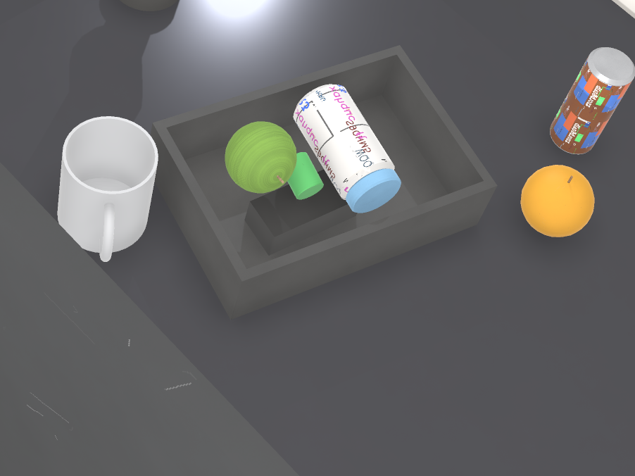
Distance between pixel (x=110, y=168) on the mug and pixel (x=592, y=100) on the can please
about 0.52 m

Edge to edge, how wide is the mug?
about 0.09 m

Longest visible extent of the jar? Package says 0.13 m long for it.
0.13 m

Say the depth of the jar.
about 1.33 m

